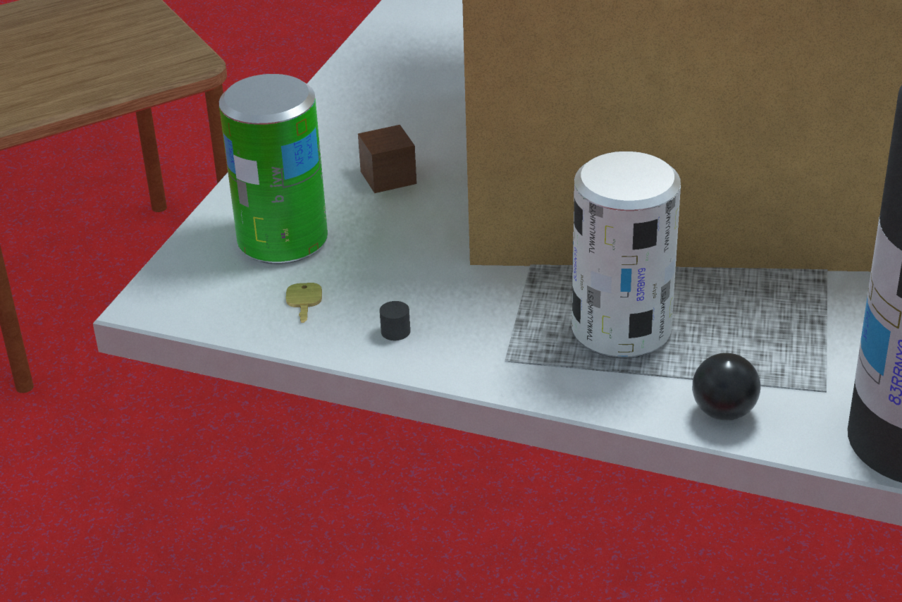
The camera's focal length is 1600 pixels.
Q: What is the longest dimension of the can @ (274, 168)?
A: Along its longest axis, the can @ (274, 168) measures 13.3 centimeters.
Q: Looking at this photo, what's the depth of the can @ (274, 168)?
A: The range from the camera to the can @ (274, 168) is 109.6 centimeters.
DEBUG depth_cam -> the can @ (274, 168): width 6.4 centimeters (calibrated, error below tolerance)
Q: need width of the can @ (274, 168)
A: Measured across, the can @ (274, 168) comes to 6.4 centimeters.
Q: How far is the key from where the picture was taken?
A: The scene depth at the key is 110.3 centimeters.
